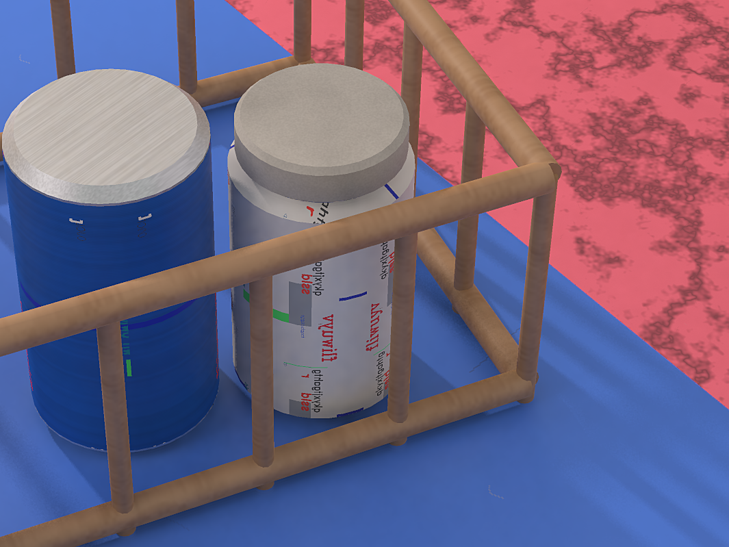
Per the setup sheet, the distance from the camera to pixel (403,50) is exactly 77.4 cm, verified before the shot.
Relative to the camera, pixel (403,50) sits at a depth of 77.4 cm.
